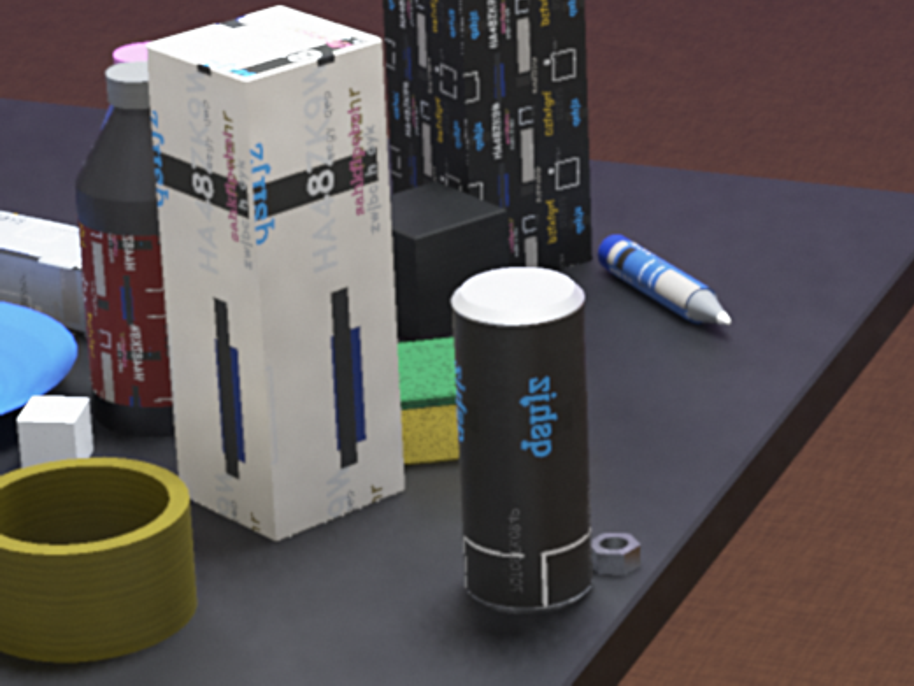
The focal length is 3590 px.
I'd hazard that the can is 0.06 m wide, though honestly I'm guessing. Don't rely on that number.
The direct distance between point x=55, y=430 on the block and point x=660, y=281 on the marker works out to 0.32 m.
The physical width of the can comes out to 0.05 m.
